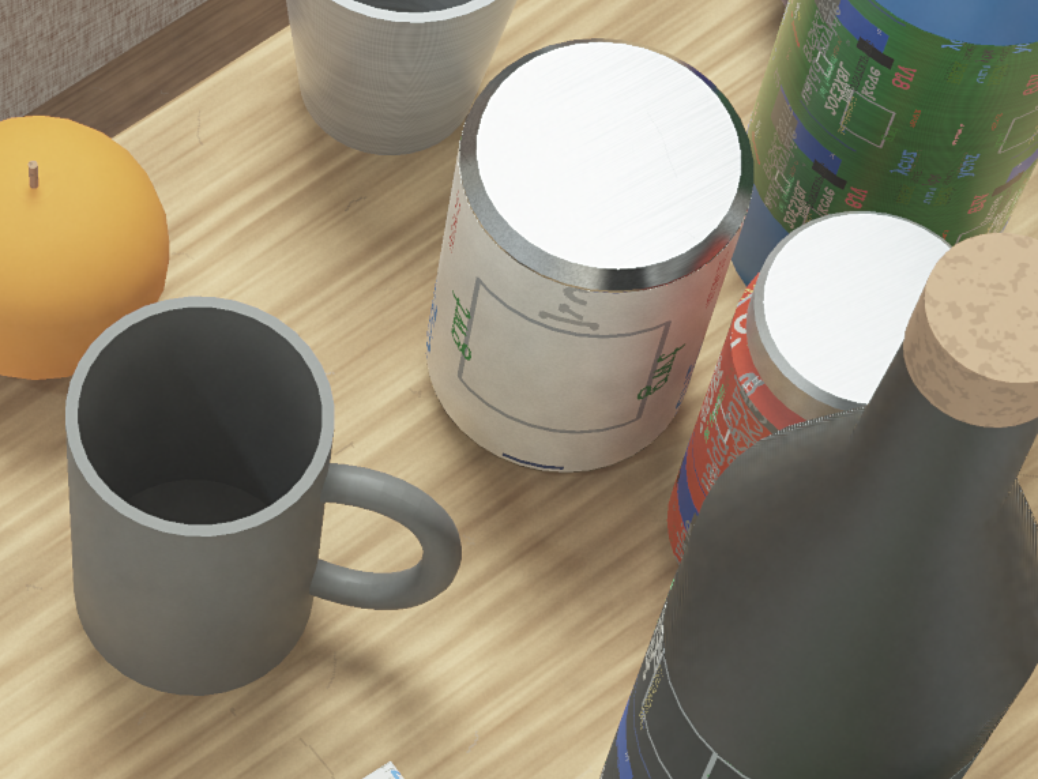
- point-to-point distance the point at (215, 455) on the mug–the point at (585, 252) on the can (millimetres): 127
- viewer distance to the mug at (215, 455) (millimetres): 850
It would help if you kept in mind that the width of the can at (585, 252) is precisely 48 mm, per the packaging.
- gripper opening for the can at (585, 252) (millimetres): 48
